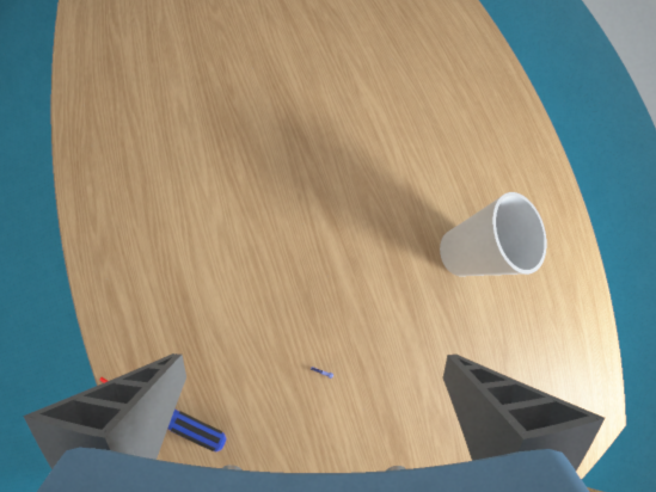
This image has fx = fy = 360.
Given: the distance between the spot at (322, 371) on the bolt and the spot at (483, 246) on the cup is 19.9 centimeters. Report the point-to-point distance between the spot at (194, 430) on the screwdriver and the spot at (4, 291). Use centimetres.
It comes to 135.4 centimeters.

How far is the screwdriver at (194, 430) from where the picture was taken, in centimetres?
It's 26.8 centimeters away.

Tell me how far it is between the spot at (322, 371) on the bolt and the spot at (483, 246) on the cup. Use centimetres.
Using the given value, 19.9 centimeters.

